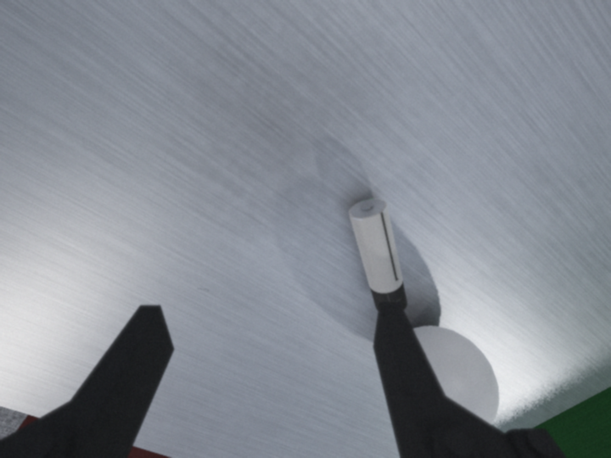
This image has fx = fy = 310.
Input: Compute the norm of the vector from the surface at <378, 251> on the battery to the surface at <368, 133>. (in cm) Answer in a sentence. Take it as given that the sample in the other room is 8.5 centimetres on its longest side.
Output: Measured point to point, the surface at <378, 251> on the battery and the surface at <368, 133> are 5.6 centimetres apart.
